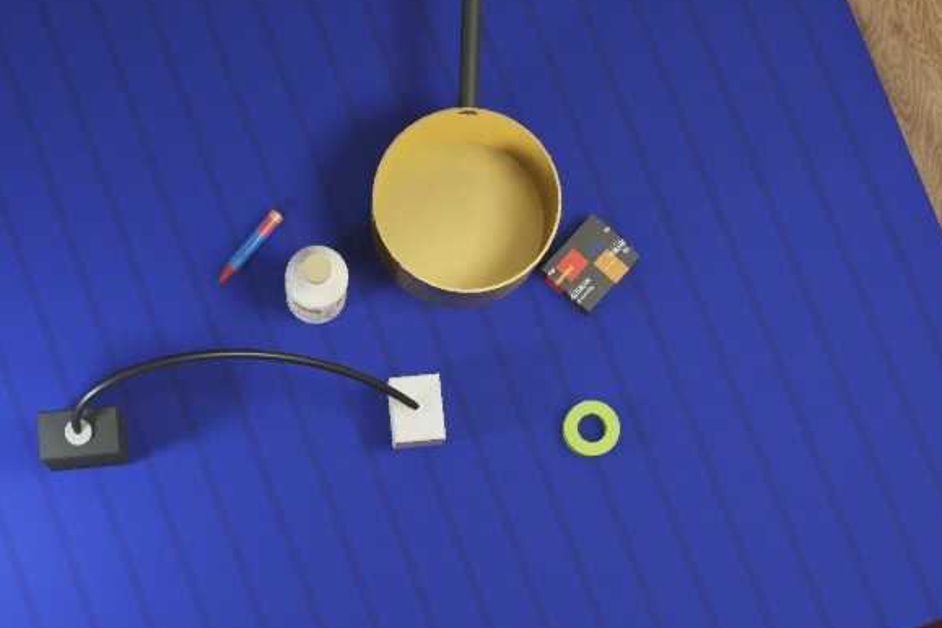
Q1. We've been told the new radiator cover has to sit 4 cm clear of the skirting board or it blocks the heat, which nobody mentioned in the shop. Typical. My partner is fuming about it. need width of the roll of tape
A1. ~6 cm.

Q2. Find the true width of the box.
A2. ~9 cm.

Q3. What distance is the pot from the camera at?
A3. ~244 cm.

